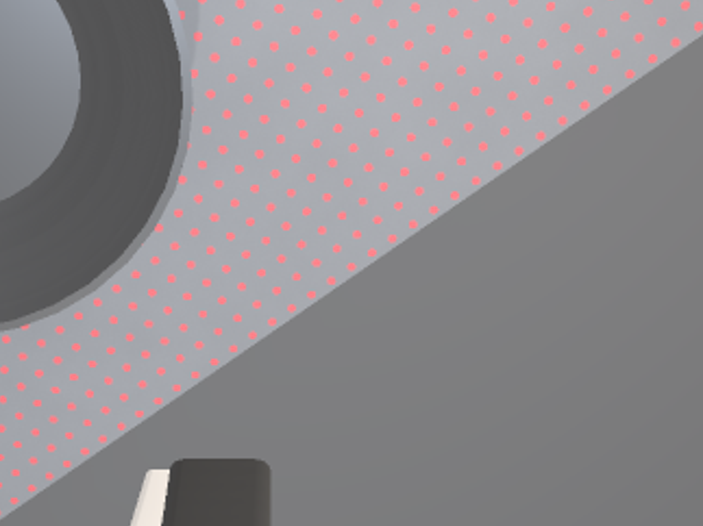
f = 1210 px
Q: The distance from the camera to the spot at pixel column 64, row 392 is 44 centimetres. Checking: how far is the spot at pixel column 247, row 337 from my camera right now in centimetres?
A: 43.6 centimetres
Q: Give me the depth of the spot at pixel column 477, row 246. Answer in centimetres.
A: 42.9 centimetres
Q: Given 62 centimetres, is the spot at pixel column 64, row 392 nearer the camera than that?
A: yes
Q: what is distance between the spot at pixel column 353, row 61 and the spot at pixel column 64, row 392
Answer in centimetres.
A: 16.1 centimetres
